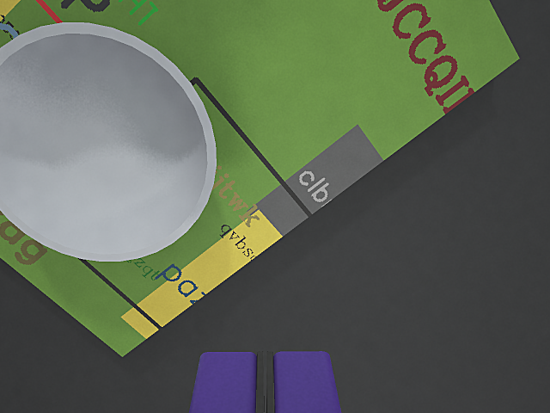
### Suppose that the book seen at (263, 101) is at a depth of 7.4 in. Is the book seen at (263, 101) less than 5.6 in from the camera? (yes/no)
no

